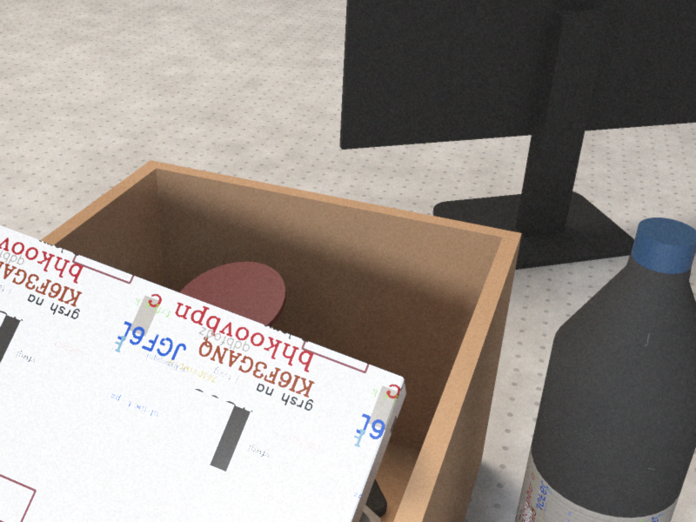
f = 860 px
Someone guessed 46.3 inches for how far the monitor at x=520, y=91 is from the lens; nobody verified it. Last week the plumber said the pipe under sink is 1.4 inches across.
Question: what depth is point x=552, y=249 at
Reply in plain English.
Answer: 40.6 inches or so.

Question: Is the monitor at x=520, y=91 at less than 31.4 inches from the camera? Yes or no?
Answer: No.

